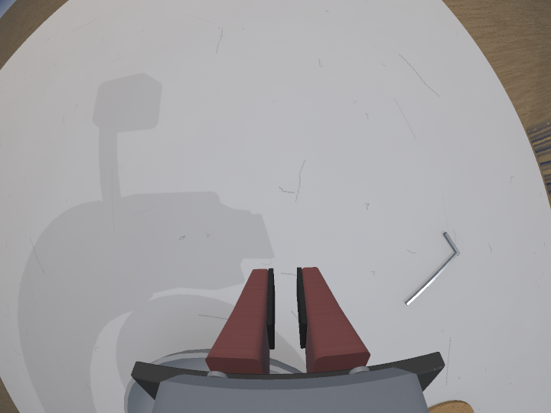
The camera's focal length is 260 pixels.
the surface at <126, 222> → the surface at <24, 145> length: 7.5 inches
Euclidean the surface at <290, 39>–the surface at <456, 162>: 6 inches
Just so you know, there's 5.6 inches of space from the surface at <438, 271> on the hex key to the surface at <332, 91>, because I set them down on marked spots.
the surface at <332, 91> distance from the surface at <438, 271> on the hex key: 5.6 inches
